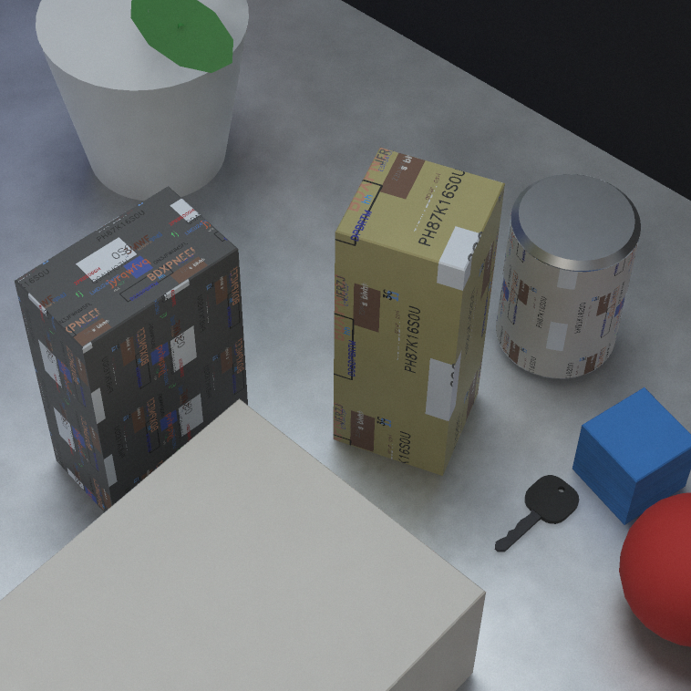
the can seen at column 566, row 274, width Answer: Approx. 72 mm
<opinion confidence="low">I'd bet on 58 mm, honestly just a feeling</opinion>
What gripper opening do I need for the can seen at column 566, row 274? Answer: Approx. 72 mm
